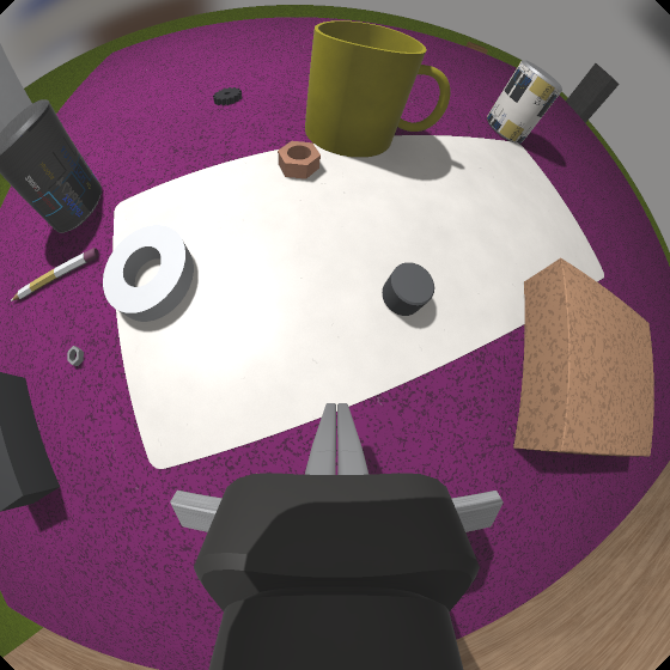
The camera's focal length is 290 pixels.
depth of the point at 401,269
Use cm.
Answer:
18 centimeters
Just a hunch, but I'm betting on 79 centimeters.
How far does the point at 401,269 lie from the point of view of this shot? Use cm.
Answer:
18 centimeters
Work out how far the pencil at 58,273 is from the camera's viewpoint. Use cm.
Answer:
16 centimeters
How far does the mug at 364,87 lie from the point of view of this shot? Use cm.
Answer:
16 centimeters
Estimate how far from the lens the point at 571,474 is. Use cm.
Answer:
19 centimeters
